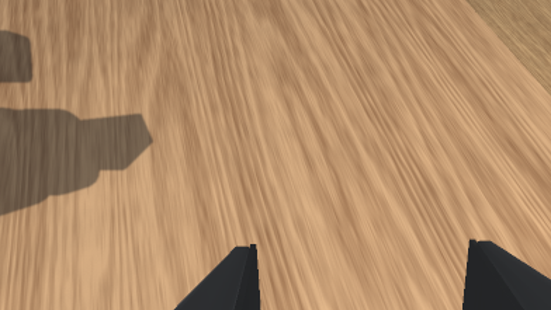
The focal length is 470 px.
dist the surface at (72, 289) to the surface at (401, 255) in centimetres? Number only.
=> 20.6
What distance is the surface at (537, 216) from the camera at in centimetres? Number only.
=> 29.4
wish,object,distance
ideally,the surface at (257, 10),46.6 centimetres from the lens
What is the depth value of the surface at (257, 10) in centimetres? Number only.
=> 47
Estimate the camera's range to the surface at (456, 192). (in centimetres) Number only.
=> 31.3
